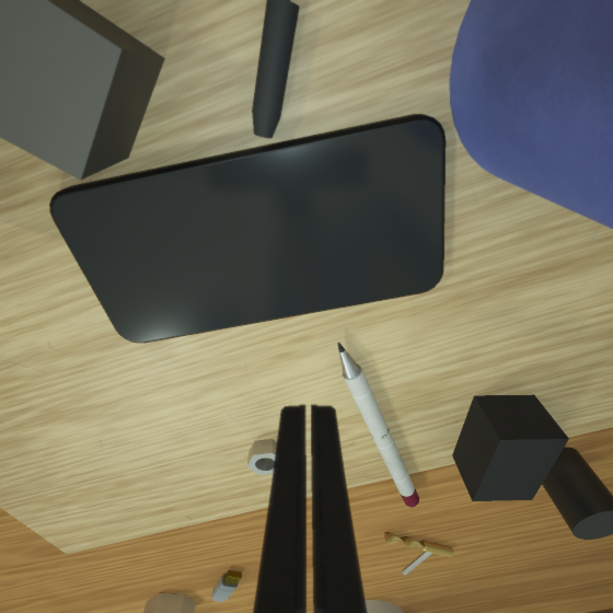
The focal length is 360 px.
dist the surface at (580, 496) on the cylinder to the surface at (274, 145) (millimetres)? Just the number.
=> 256
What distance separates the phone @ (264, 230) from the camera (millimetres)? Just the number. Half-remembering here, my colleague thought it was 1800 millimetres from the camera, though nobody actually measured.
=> 143
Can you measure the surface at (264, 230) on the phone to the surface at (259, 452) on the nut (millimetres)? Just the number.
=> 134
